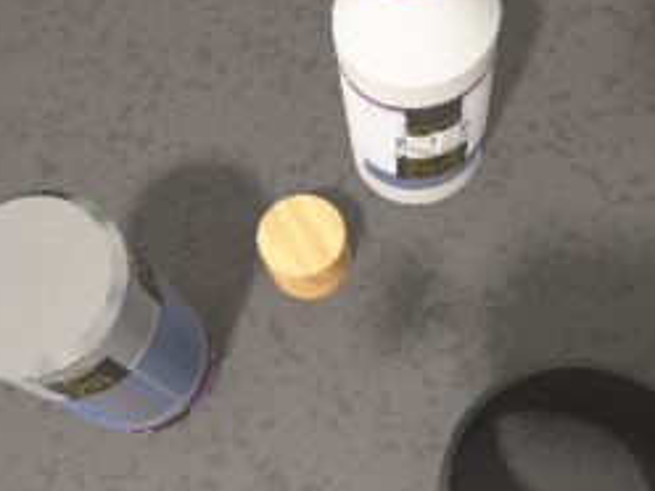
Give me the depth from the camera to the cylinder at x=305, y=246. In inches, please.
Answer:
14
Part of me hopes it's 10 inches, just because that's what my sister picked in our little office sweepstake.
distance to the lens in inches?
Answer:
14
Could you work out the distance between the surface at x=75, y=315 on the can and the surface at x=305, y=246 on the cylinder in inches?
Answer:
4.9
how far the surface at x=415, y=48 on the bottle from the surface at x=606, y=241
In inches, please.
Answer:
5.6
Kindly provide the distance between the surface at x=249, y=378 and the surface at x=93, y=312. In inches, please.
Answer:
4.9
